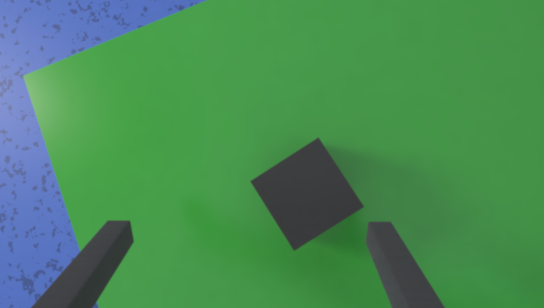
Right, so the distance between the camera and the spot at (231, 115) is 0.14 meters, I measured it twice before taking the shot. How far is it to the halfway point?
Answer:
0.07 meters
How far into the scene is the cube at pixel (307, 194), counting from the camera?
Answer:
0.11 meters
